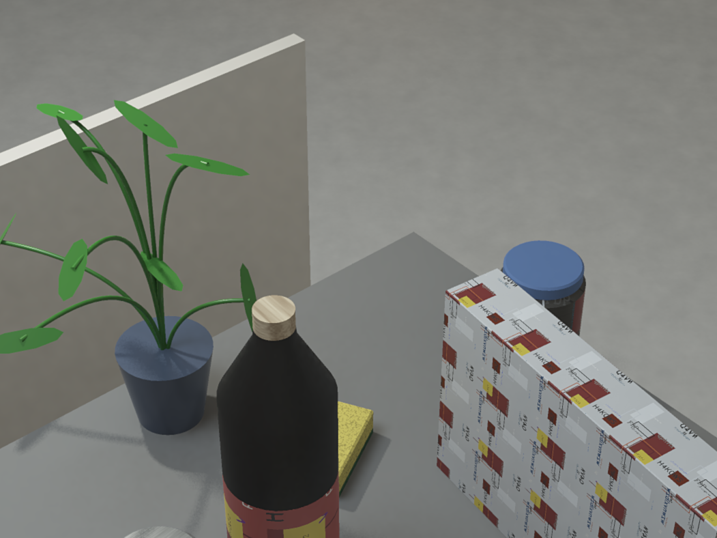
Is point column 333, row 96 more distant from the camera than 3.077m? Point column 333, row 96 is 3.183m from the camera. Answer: yes
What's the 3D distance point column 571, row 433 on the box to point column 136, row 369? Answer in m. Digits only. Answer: 0.431
